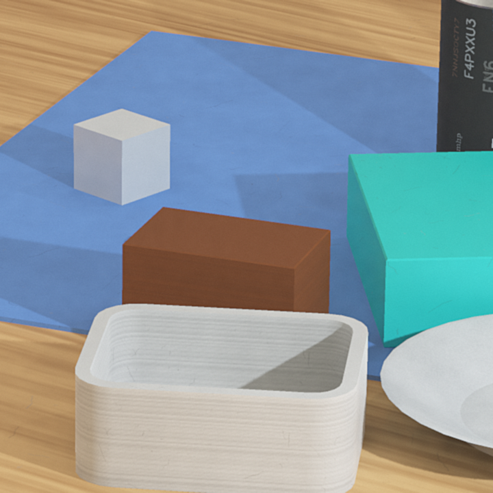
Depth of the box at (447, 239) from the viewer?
5.7 ft.
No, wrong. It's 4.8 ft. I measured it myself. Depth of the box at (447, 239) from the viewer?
4.8 ft.
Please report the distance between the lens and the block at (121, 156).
5.2 ft.
